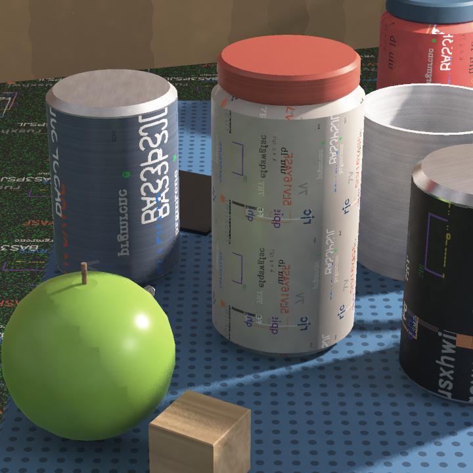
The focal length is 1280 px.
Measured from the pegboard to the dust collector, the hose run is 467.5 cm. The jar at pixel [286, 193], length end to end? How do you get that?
Distance from the camera ~ 64.9 cm
Edge pixels: (288, 35), (288, 357)
Size in the image = 357 - 35 = 322 px
True size = distance from the camera * size in the image / focal length = 64.9 * 322 / 1280 = 16.3 cm
